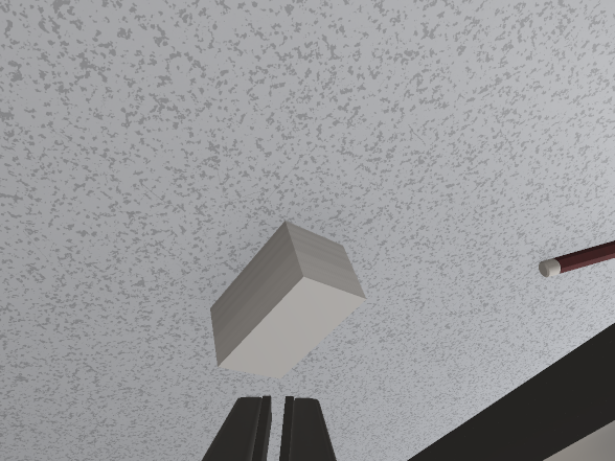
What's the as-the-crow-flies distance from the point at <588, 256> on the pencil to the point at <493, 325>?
3.3 inches
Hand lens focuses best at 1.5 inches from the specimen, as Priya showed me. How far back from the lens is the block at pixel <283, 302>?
8.3 inches
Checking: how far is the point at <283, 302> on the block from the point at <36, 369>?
6.1 inches
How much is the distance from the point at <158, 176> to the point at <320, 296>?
3.5 inches
